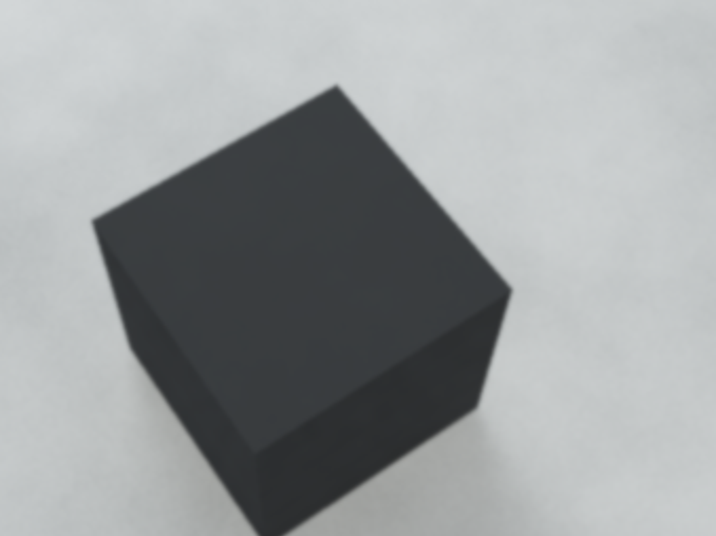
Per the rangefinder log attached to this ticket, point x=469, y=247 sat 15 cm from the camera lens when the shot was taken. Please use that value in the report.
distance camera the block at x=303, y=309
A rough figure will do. About 15 cm
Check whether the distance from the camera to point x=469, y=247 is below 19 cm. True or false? True
